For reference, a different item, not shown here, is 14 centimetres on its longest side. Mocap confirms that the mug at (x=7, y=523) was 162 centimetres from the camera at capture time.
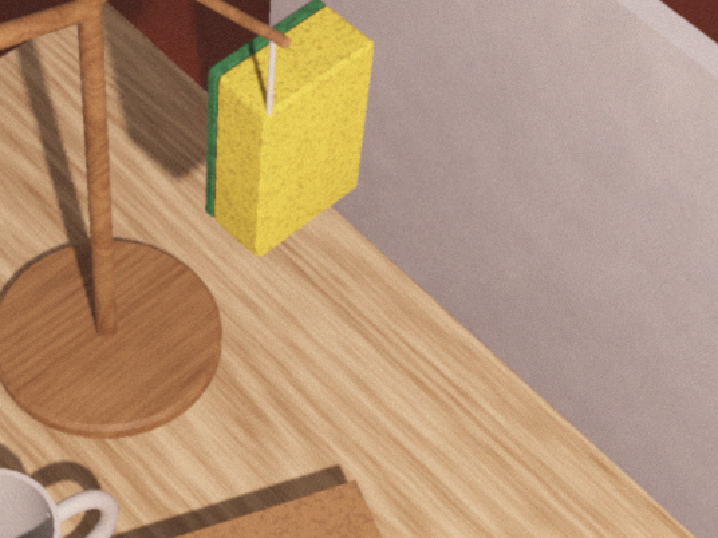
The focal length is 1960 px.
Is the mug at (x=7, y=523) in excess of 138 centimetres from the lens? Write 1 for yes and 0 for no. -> 1
